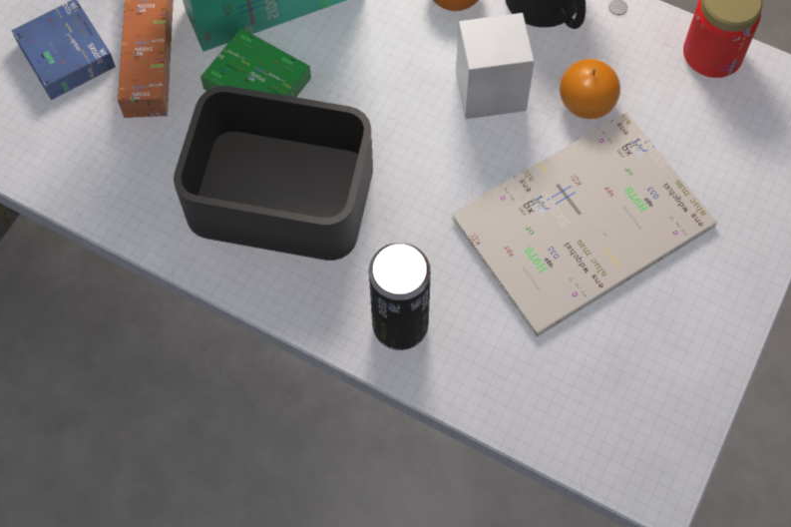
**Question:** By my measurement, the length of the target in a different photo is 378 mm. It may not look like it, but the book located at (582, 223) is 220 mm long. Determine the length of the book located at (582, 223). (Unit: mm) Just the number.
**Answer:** 220

